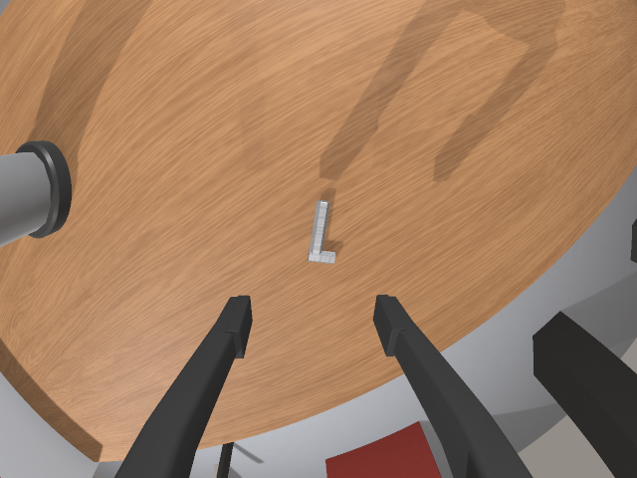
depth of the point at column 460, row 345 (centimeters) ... 145.2
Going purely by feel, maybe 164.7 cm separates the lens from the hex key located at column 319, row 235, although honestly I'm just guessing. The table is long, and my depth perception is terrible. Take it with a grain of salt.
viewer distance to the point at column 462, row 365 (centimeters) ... 151.6
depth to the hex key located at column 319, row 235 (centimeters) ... 19.3
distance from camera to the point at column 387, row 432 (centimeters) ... 167.1
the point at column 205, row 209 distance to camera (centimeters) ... 18.9
